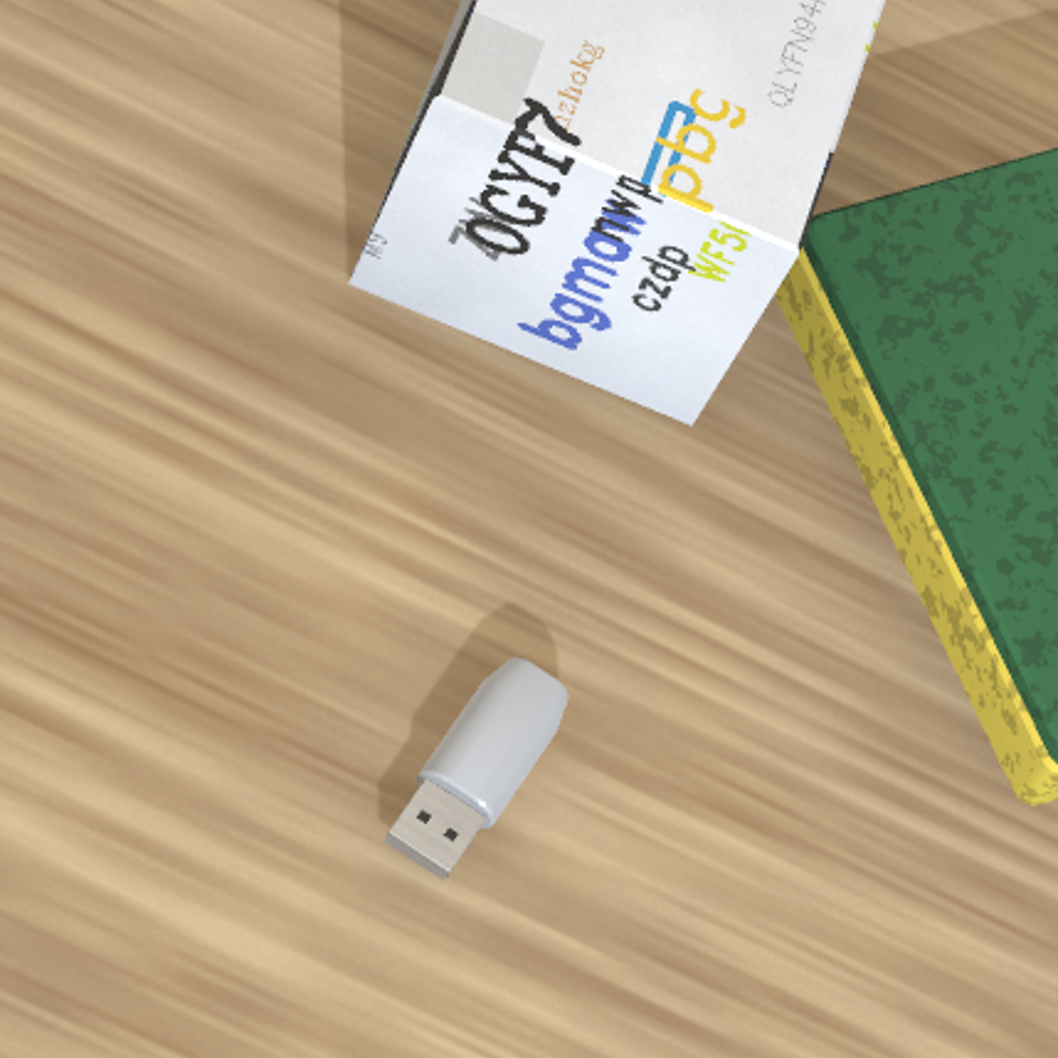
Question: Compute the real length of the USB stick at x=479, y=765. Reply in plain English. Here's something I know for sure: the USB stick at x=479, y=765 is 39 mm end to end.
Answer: The span of the USB stick at x=479, y=765 along its longest direction is 39 mm.

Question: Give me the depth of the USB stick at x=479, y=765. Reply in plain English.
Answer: The USB stick at x=479, y=765 is at a depth of 773 mm.

